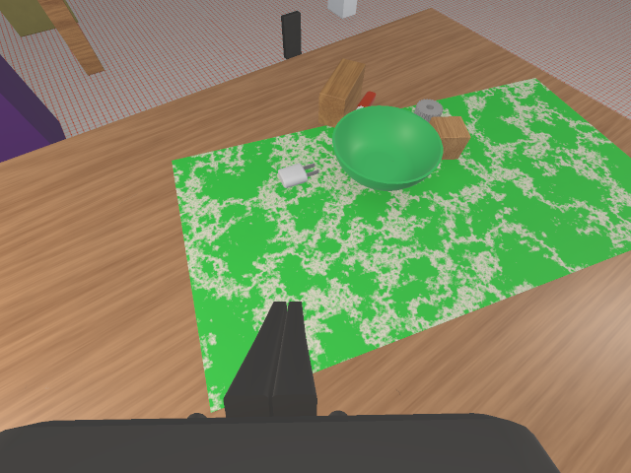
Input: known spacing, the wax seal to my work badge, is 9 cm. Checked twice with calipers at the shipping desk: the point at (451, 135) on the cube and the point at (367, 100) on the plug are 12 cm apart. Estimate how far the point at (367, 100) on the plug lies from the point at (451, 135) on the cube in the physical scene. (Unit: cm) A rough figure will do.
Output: 12 cm
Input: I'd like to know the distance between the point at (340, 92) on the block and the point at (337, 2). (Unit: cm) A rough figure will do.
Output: roughly 199 cm
